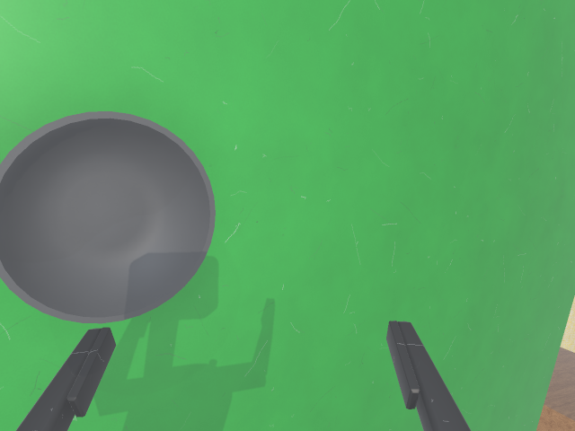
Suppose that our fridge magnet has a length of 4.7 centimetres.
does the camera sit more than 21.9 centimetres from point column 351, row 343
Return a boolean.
True
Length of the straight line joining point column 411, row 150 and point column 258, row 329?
Roughly 19 centimetres
